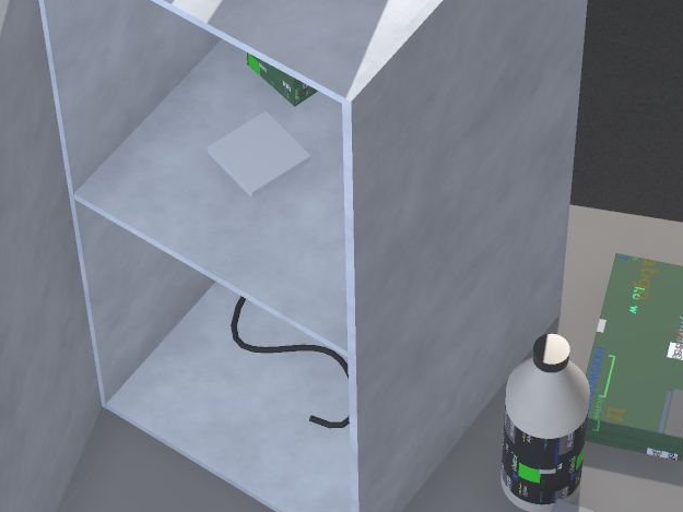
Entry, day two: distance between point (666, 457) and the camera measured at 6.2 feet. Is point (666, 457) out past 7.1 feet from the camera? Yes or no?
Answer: No
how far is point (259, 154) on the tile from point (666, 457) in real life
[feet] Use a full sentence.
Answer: Taking depth into account, point (259, 154) on the tile and point (666, 457) are 1.2 feet apart.
